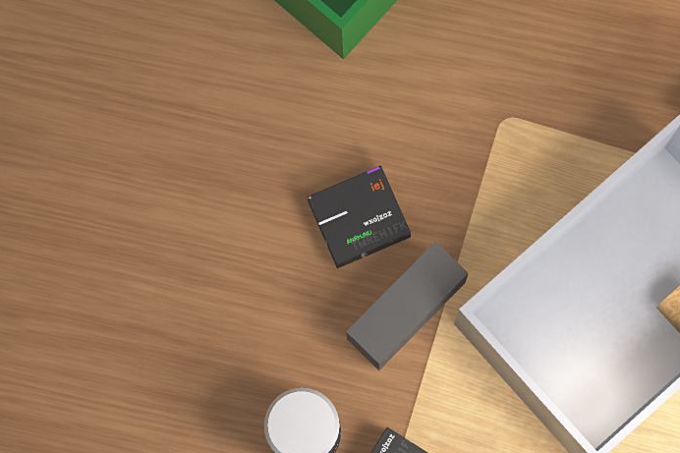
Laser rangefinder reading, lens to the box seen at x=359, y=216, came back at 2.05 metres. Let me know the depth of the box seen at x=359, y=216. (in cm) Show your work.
Distance from the camera = 205.0 cm (from the question)
Answer: 205.0 cm
